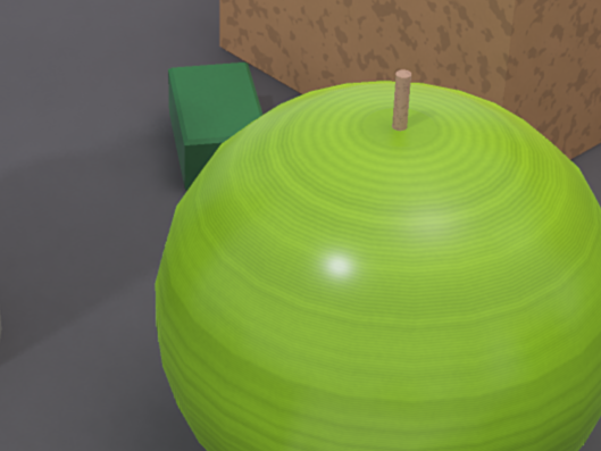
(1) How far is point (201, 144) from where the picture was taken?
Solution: about 379 millimeters
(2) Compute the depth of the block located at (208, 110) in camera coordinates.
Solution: about 389 millimeters
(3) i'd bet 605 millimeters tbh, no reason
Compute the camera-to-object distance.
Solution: about 389 millimeters
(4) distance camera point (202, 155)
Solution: about 381 millimeters
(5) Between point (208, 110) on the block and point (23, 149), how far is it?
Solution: about 49 millimeters
